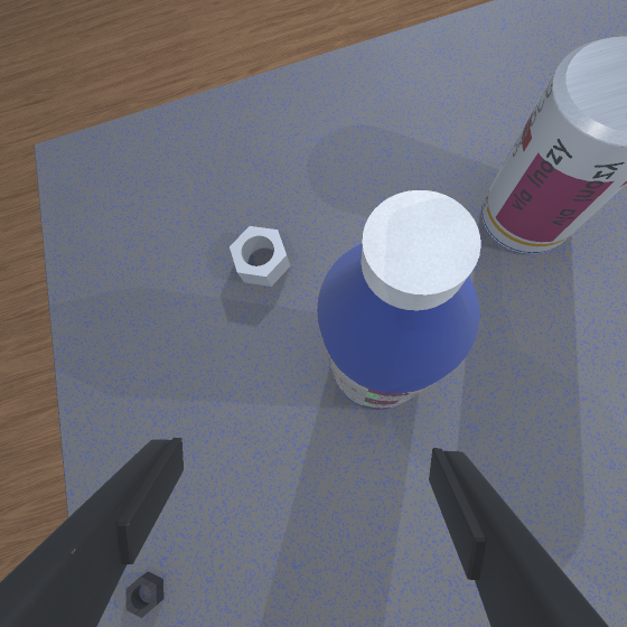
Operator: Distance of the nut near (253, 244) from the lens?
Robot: approx. 30.9 cm
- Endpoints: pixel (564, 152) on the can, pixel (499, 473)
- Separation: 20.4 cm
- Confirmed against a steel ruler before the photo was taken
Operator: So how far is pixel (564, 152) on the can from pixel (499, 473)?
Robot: 20.4 cm
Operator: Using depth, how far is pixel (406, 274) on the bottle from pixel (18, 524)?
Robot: approx. 154.9 cm
